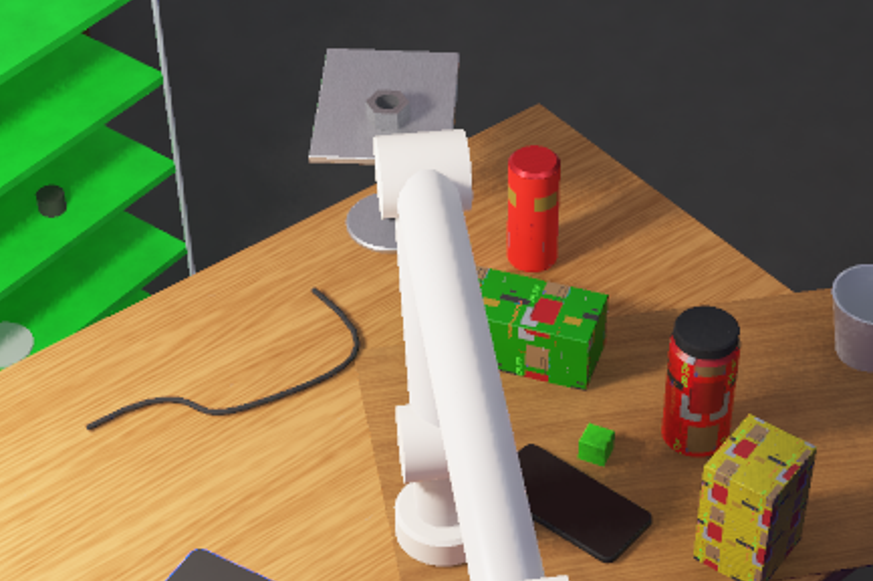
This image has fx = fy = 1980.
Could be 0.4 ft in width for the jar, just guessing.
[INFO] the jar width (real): 0.2 ft.
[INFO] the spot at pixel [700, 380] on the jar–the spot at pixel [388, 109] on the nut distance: 1.4 ft.
